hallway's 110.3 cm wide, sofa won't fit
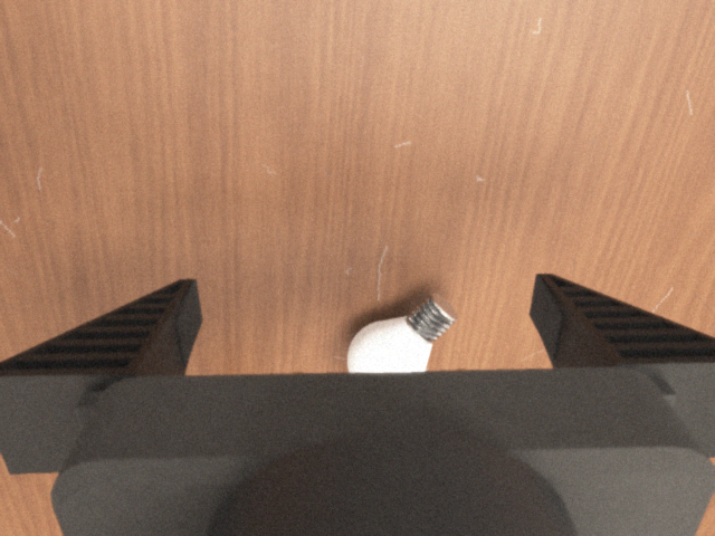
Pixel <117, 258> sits 25.3 cm from the camera.
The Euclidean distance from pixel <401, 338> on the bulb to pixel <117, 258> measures 12.9 cm.
